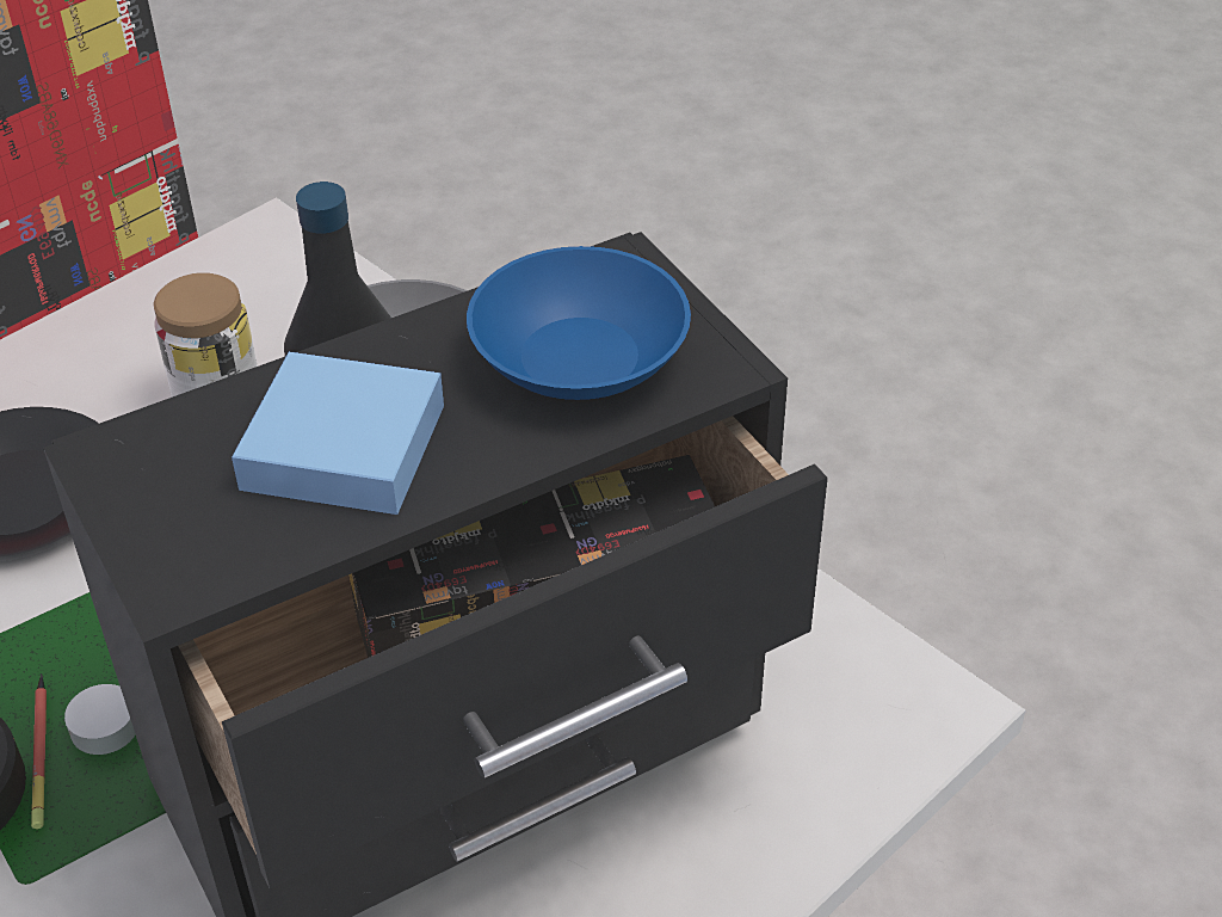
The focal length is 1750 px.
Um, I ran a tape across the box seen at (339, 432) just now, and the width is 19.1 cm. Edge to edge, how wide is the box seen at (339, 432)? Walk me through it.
Physical size = 19.1 cm (as stated)
No estimate is needed, so the answer is 19.1 cm.
